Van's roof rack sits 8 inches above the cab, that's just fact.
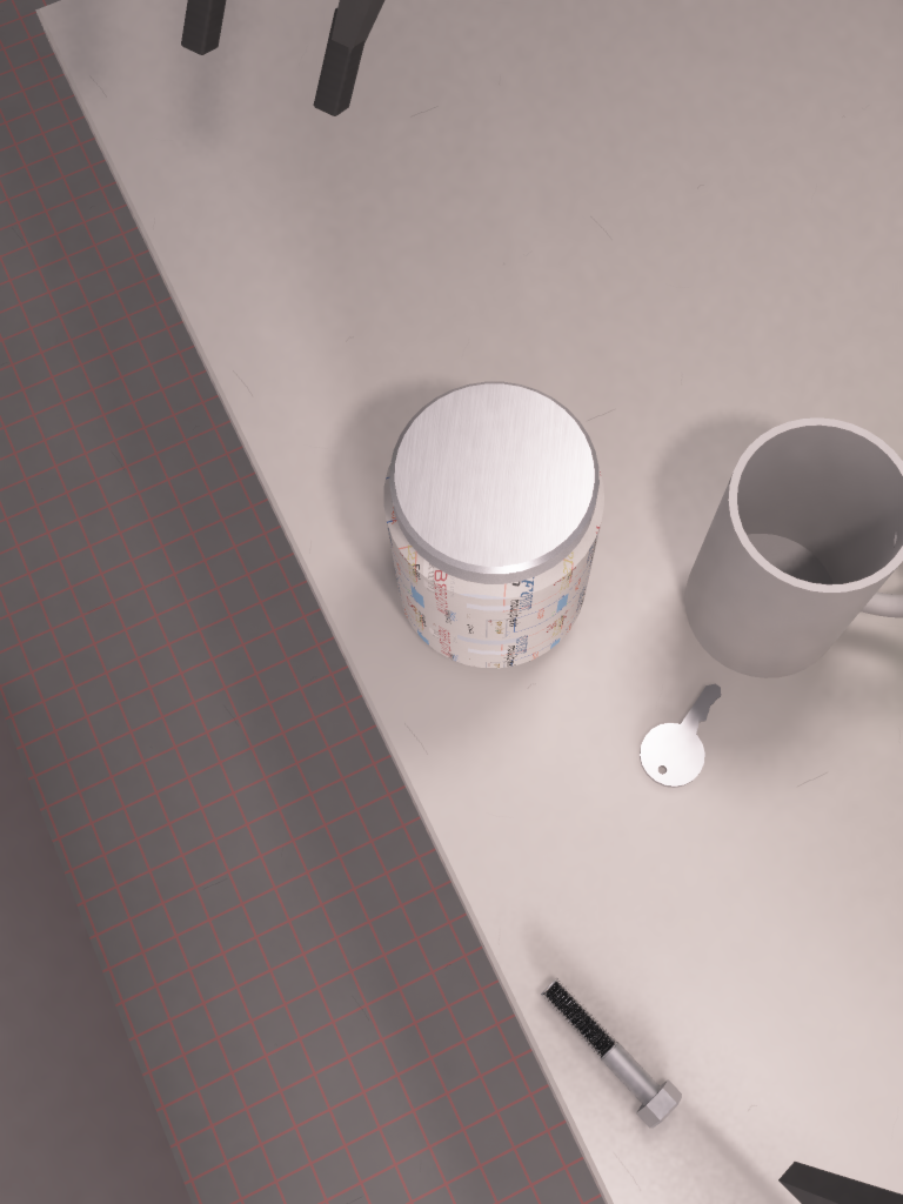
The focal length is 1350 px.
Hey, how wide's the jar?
3.1 inches
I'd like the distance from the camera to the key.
22.5 inches
